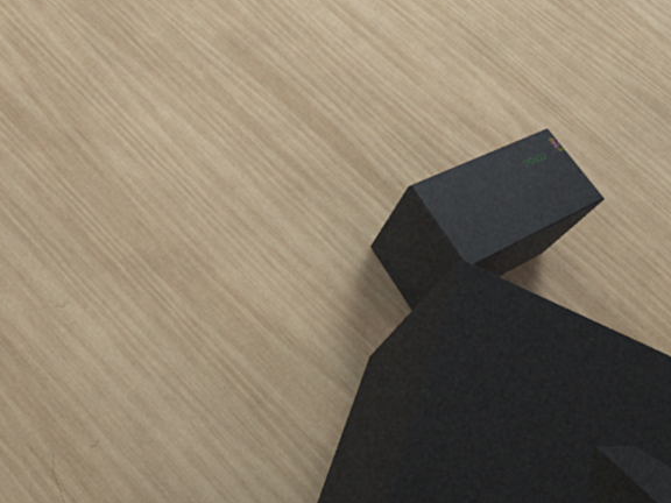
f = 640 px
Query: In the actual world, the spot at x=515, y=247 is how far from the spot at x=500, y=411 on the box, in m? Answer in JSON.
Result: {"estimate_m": 0.092}
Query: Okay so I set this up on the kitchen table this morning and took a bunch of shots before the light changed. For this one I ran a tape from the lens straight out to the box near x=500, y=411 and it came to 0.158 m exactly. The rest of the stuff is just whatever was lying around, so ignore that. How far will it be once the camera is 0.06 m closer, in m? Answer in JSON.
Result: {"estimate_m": 0.098}
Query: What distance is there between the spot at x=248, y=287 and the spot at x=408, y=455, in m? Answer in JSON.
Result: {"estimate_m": 0.12}
